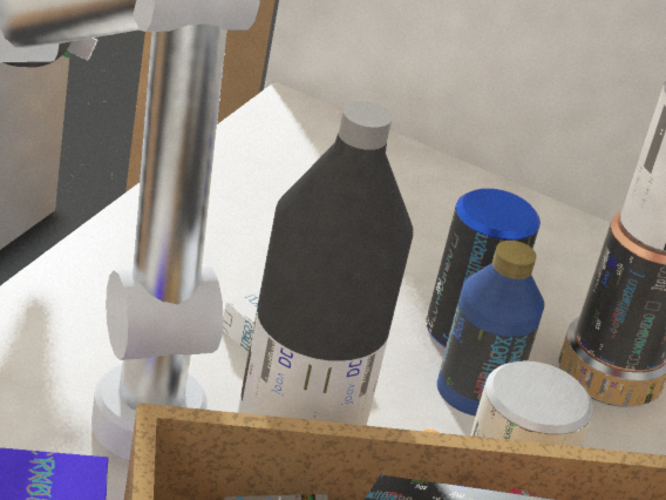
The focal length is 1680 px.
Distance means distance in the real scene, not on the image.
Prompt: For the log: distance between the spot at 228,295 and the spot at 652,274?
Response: Just about 33.7 centimetres.

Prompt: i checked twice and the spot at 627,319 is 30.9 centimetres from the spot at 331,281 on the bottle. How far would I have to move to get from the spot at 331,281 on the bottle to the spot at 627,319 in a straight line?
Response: It comes to 30.9 centimetres.

